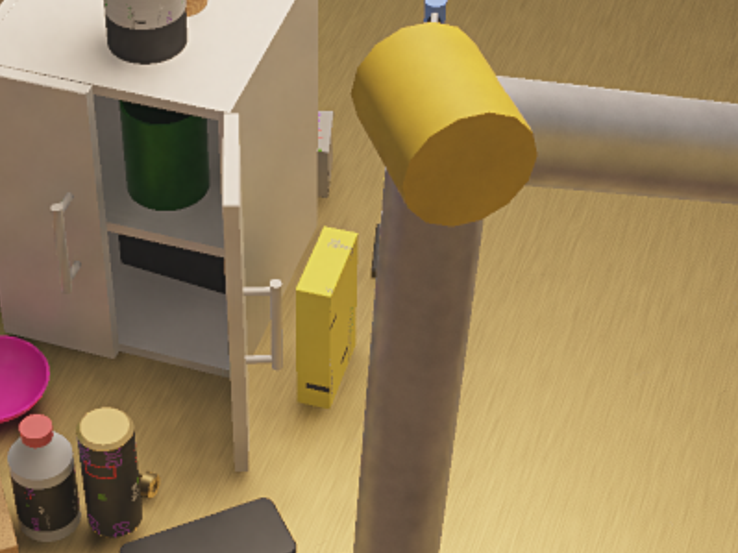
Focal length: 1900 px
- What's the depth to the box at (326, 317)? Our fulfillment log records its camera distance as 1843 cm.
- I think there's been a mix-up: it looks like 1843 mm, not 1843 cm.
